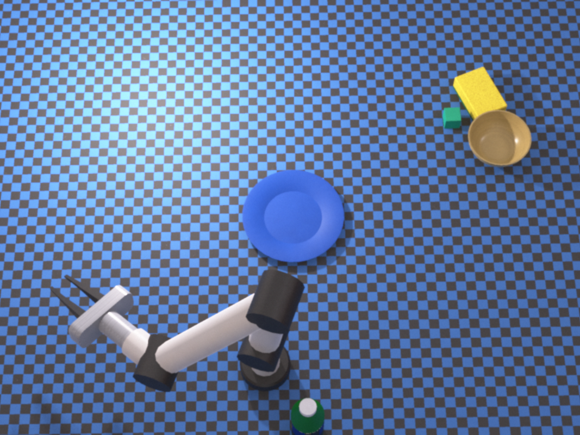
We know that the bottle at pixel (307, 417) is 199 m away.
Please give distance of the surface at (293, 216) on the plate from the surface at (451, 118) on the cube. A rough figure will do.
Around 39 cm.
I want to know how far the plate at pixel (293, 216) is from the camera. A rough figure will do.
Around 232 cm.
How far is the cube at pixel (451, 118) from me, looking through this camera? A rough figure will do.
Around 238 cm.
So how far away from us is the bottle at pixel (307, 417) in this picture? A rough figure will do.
I think there's been a mix-up: it looks like 199 cm, not 199 m.
